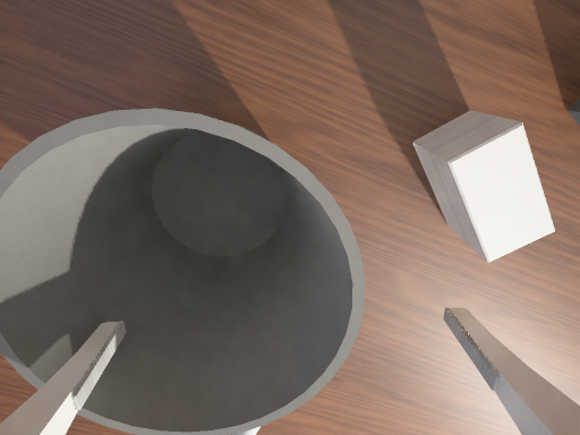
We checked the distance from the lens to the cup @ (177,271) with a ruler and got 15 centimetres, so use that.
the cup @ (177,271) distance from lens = 15 centimetres.
